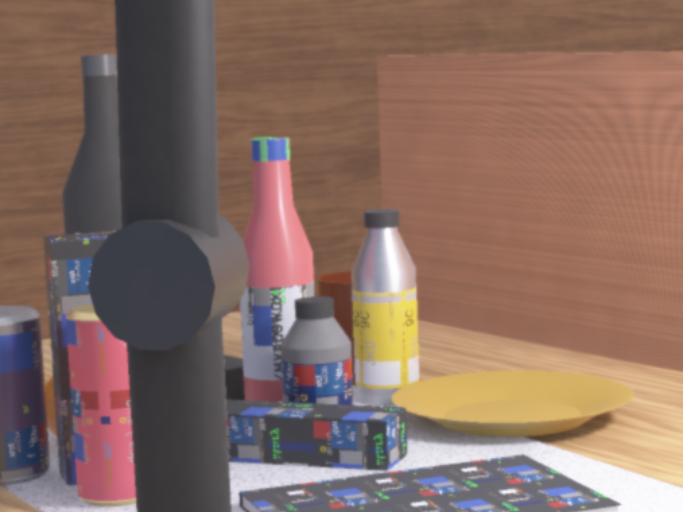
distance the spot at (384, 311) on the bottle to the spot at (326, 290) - 0.1 meters
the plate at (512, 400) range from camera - 1.4 meters
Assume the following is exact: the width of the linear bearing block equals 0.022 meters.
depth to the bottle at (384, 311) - 1.4 meters
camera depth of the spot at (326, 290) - 1.5 meters
